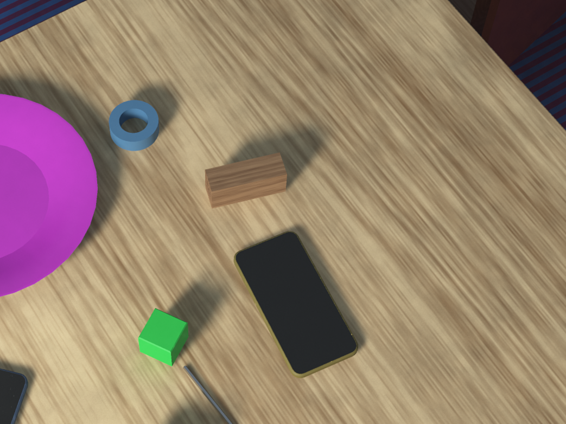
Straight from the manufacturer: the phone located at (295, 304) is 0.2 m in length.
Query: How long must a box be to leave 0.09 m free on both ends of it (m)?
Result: 0.38 m
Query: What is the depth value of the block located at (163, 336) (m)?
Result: 1.69 m
